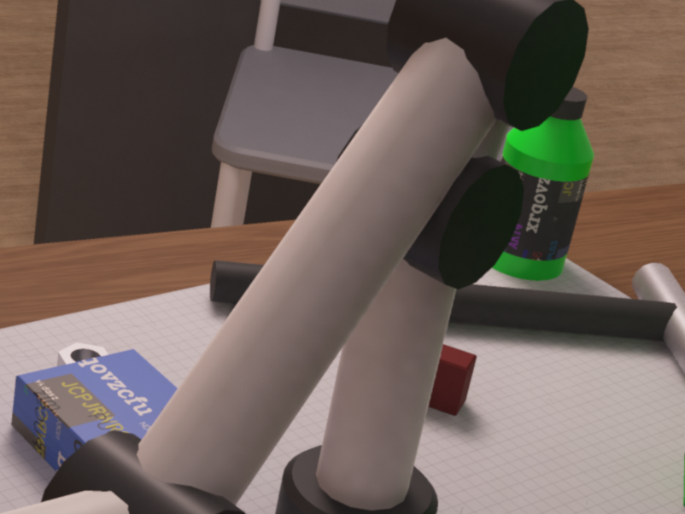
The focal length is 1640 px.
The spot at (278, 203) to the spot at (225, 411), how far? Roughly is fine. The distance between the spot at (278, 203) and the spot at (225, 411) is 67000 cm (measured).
67000 cm can't be right. It looks like about 214 cm.

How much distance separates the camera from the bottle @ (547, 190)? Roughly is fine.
105 cm

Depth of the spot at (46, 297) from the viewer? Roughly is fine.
95 cm

